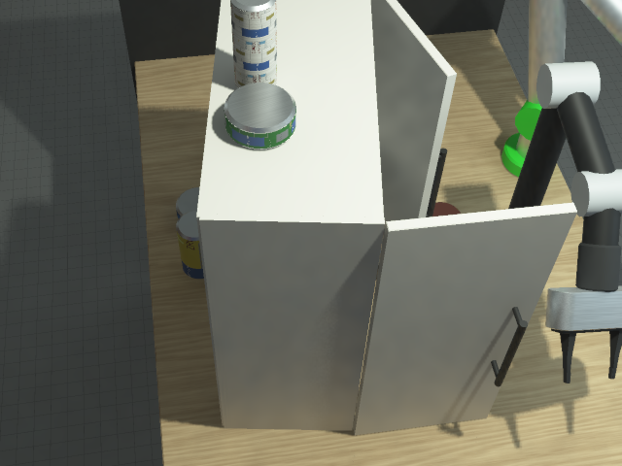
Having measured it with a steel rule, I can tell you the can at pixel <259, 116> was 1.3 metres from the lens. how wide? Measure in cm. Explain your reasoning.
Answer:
Distance from the camera = 130.0 cm (as stated)
Edge pixels: (224, 116), (295, 116)
Span in the image = 295 - 224 = 71 px
Focal length ≈ 850 px
Real span = distance from the camera · span in the image / focal length = 130.0 · 71 / 850 = 10.9 cm
